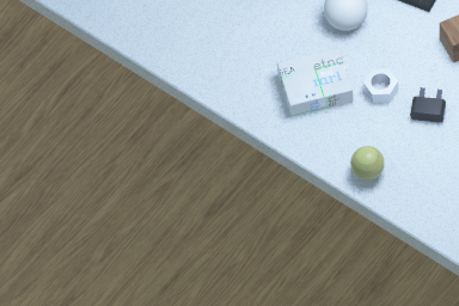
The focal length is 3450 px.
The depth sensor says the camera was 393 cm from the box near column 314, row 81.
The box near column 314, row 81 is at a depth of 393 cm.
